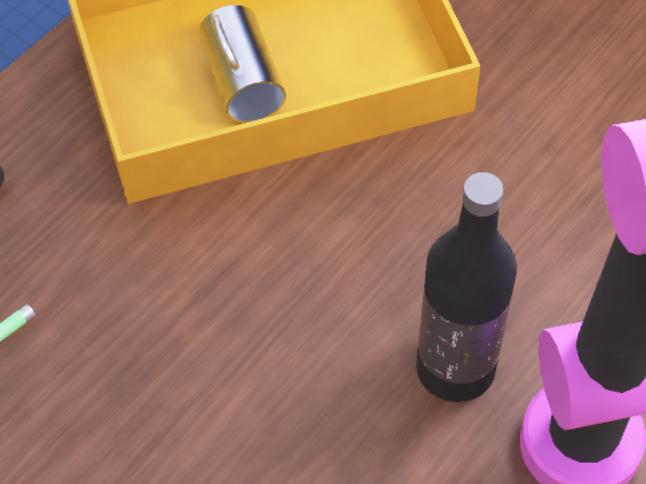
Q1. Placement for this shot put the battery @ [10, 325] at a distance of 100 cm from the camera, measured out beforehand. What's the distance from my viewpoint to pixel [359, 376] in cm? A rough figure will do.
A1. 99 cm from the camera.

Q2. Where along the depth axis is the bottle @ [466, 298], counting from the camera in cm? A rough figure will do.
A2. 86 cm.

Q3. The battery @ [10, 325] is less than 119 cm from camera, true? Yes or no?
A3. Yes

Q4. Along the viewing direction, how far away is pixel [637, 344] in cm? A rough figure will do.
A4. 77 cm from the camera.

